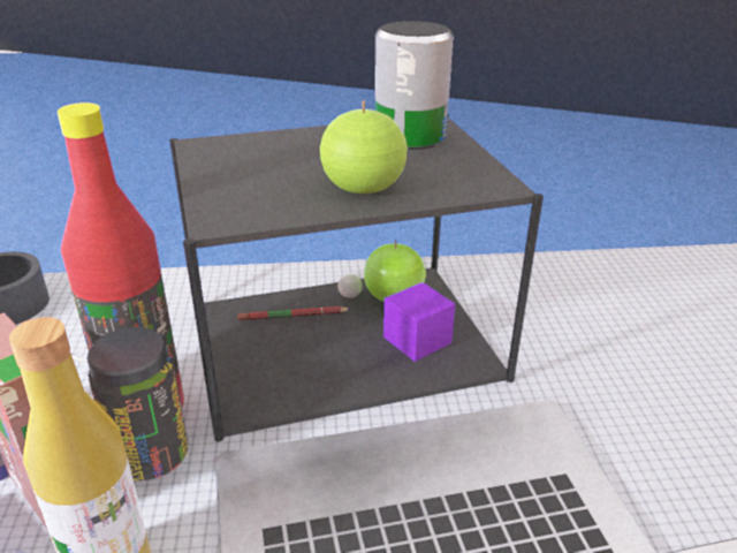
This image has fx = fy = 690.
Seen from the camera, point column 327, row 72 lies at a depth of 4113 mm.
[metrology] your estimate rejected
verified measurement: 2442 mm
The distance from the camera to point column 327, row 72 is 2442 mm.
